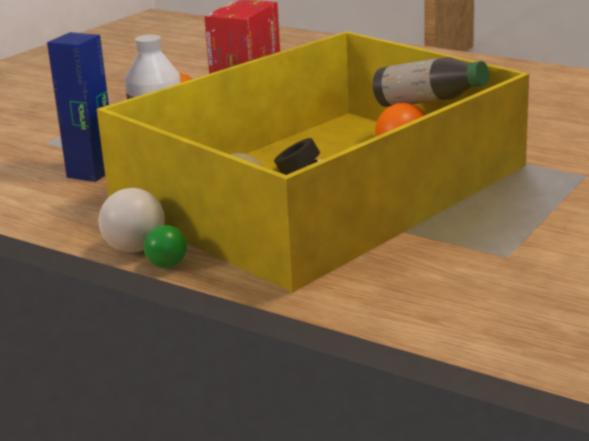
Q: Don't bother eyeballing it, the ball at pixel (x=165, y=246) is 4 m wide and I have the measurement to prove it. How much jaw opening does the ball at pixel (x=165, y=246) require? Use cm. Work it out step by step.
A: 4 m can't be right, so I'll go by the picture.
Distance from the camera ≈ 102.0 cm
Endpoints: (144, 249), (186, 243)
Apparent span = √((186 - 144)² + (249 - 243)²) = 42 px
Focal length ≈ 1020 px
Physical span = distance from the camera × apparent span / focal length = 102.0 × 42 / 1020 = 4.2 cm
